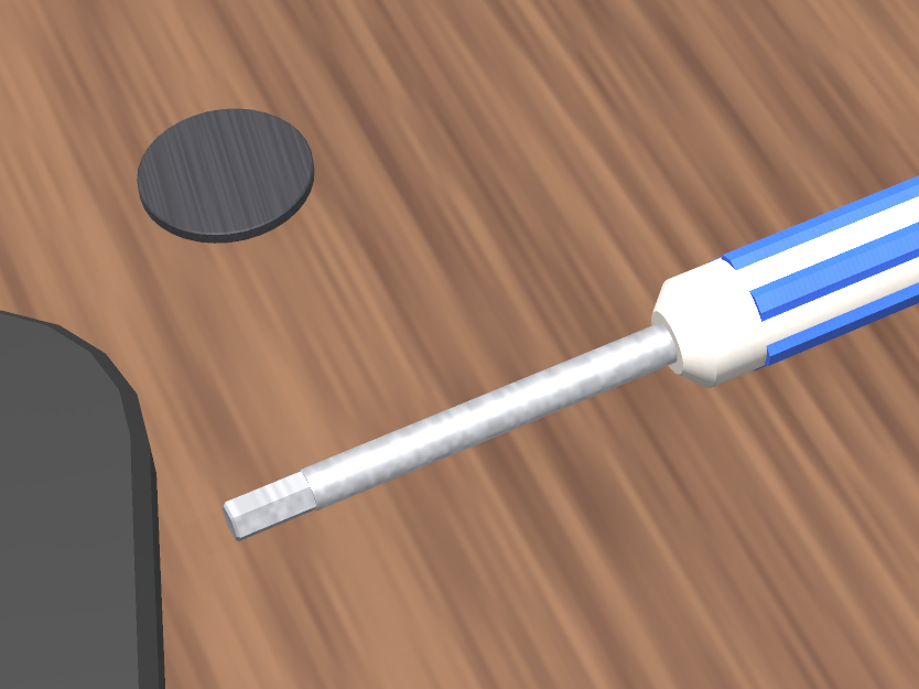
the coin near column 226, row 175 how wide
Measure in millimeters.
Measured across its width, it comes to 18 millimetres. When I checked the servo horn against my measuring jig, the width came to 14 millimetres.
18
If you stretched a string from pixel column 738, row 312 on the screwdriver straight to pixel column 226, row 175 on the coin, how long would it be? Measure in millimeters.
60
